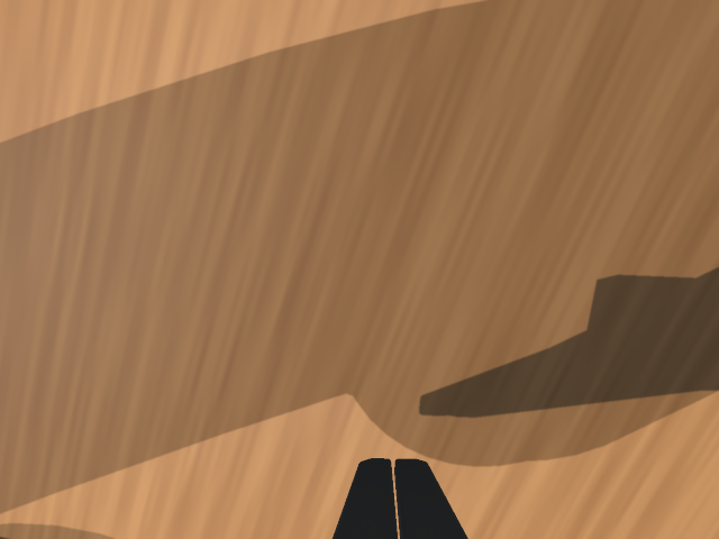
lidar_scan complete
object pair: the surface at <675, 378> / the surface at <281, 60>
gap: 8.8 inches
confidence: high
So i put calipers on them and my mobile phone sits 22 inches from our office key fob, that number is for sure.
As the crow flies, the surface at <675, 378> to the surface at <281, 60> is 8.8 inches.
